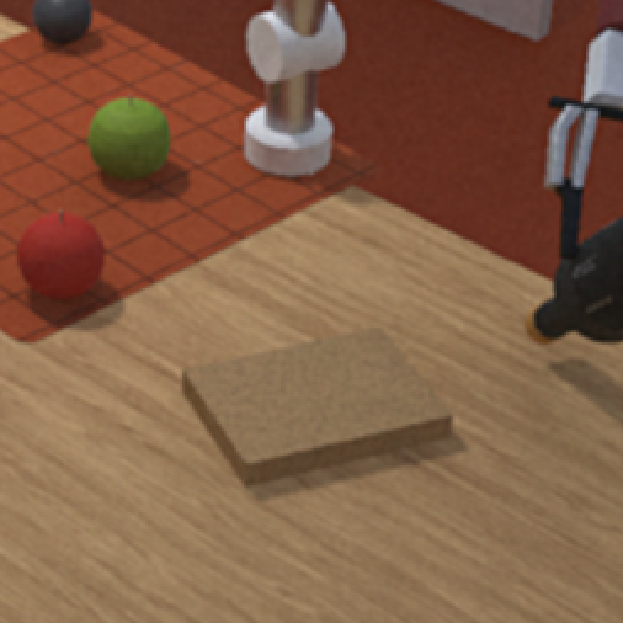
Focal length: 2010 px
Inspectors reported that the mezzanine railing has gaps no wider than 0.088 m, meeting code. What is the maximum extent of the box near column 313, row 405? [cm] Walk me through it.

Depth ≈ 146.3 cm
Endpoints: (207, 430), (423, 379)
Apparent size = √((423 - 207)² + (430 - 379)²) = 222 px
Physical size = depth · apparent size / focal length = 146.3 · 222 / 2010 = 16.2 cm
